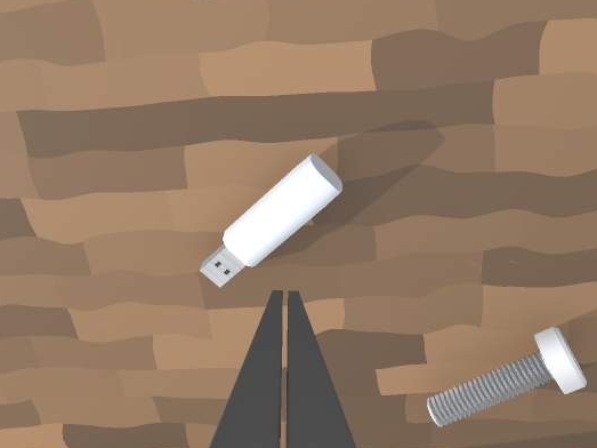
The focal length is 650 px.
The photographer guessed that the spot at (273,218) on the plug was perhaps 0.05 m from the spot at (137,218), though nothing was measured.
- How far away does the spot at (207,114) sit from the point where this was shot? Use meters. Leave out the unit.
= 0.18
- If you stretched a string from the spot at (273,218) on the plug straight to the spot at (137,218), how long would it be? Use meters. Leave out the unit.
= 0.04
